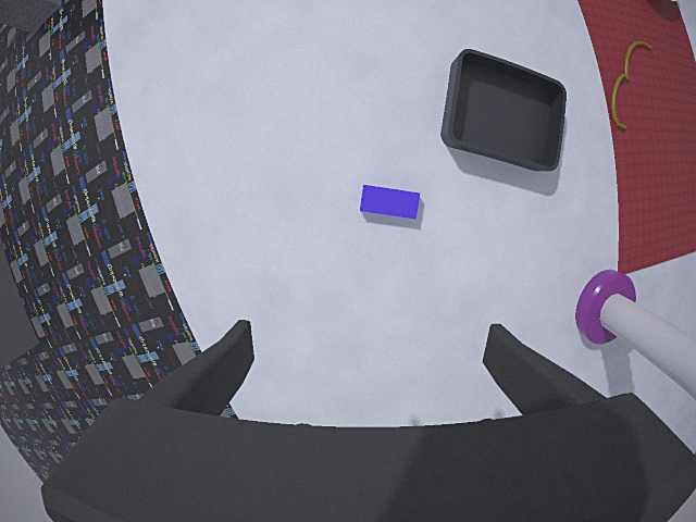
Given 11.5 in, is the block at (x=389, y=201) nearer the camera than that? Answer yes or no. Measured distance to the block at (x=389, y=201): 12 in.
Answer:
no
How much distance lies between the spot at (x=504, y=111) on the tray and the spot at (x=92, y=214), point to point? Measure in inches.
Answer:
roughly 66.5 in
